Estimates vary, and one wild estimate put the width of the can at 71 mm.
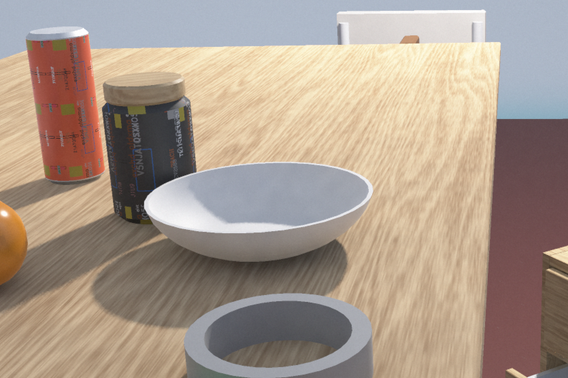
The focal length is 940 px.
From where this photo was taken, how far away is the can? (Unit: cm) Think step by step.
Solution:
Physical size ≈ 5.2 cm
Edges: (35, 109), (96, 101)
Size in pixels = √((96 - 35)² + (109 - 101)²) = 62 px
Distance = focal length × physical size / size in pixels = 940 × 5.2 / 62 = 78.8 cm
